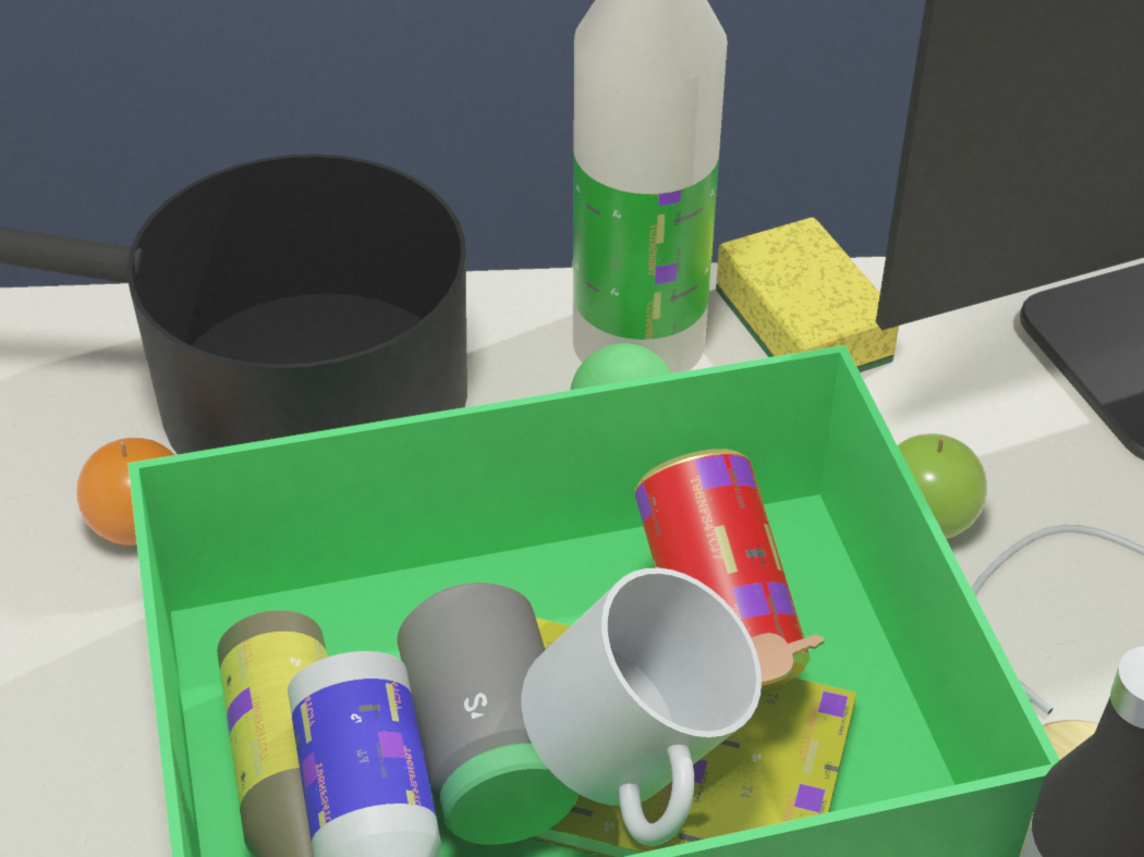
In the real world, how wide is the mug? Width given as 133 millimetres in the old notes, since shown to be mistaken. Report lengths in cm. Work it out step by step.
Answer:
Distance ≈ 91.3 cm
Edges: (572, 788), (722, 598)
Size in the image = √((722 - 572)² + (788 - 598)²) = 242 px
Focal length ≈ 1890 px
Physical size = distance · size in the image / focal length = 91.3 · 242 / 1890 = 11.7 cm
